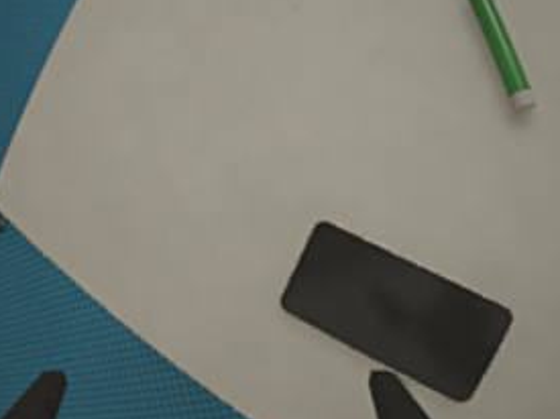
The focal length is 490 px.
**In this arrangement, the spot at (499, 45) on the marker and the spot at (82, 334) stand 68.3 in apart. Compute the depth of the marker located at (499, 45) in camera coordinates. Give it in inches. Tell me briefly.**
15 in from the camera.

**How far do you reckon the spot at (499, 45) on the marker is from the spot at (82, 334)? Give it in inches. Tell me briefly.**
Using the given value, 68.3 in.

